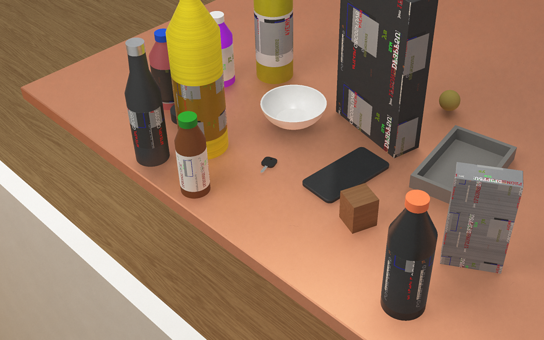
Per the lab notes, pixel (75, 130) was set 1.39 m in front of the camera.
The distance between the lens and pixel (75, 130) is 1.39 m.
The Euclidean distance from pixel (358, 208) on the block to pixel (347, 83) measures 0.31 m.
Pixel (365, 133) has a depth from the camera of 1.34 m.
